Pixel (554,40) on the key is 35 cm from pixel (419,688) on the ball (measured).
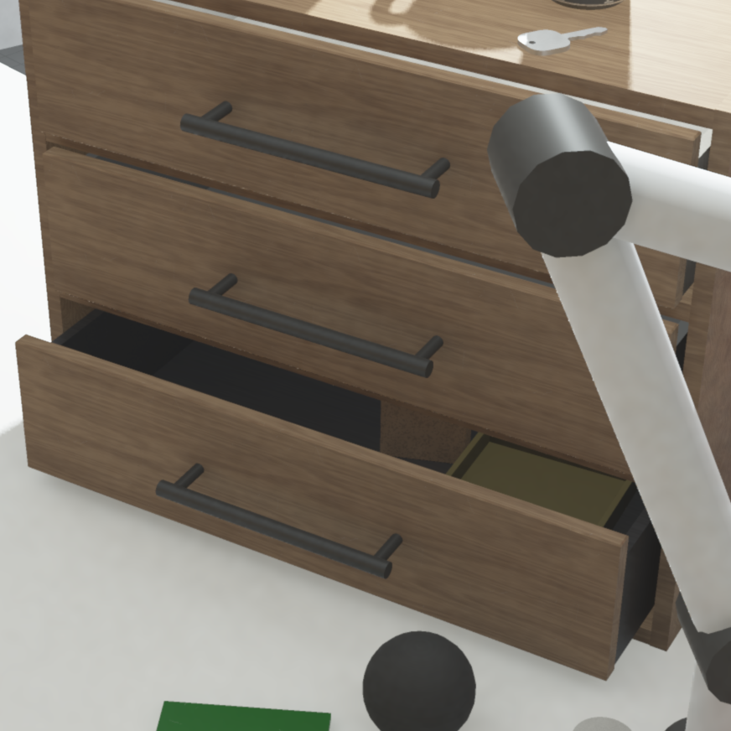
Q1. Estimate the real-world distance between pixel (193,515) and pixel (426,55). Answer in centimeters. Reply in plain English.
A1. Straight line: 34.6 cm.

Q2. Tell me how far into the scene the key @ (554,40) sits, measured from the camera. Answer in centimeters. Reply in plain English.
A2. It's 98.7 cm away.

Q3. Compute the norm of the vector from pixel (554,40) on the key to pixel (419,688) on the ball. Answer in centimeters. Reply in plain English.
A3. I get 35 cm.

